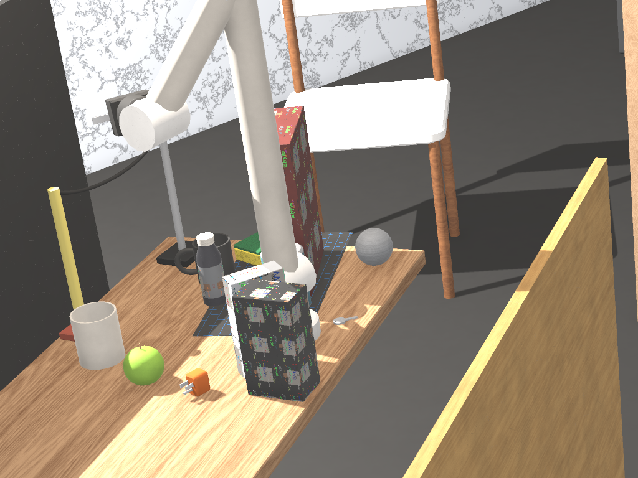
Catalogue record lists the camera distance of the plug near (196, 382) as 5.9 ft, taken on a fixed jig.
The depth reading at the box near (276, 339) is 5.7 ft.
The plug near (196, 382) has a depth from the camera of 5.9 ft.
